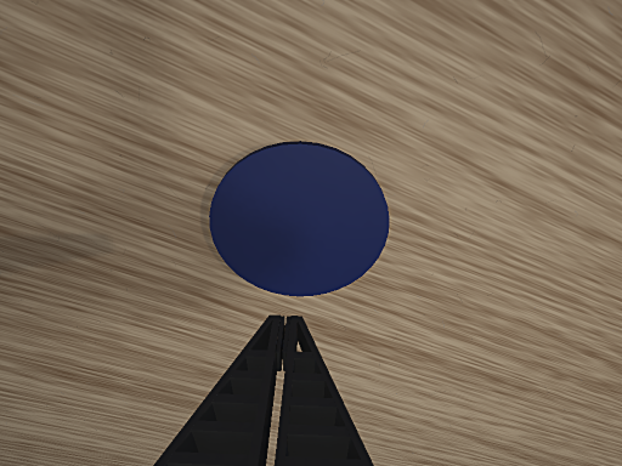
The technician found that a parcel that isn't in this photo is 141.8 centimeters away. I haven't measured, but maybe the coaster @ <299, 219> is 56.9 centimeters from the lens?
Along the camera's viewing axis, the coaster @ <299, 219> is 17.9 centimeters out.
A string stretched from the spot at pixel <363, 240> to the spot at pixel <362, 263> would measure 1.6 centimeters.
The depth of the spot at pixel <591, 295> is 21.4 centimeters.
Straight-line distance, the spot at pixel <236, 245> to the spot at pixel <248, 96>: 7.7 centimeters.
